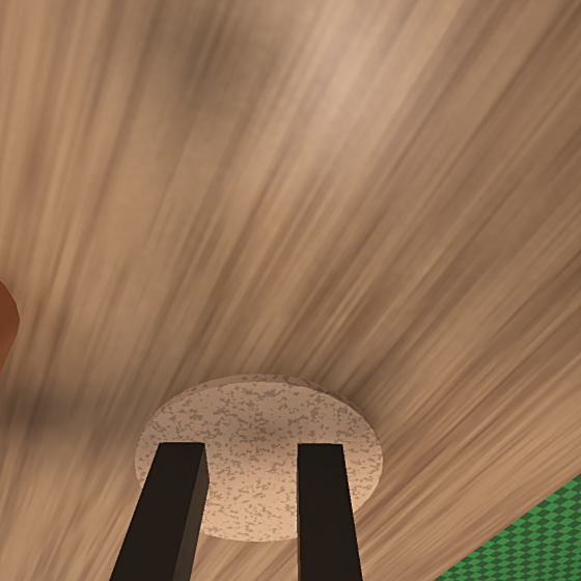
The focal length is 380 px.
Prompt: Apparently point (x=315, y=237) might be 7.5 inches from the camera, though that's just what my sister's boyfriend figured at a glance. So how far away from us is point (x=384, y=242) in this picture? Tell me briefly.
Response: Estimated at 4.4 inches.

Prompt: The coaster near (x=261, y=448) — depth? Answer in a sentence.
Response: It's about 5.8 inches away.

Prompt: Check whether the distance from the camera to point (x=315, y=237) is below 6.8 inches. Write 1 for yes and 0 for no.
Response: 1

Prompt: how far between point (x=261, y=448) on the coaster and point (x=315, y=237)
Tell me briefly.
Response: Roughly 3.4 inches.

